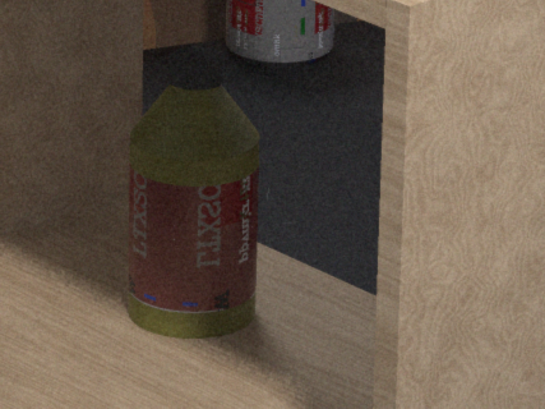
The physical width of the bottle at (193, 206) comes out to 0.07 m.
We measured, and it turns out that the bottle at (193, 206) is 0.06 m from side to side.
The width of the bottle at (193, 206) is 0.06 m.
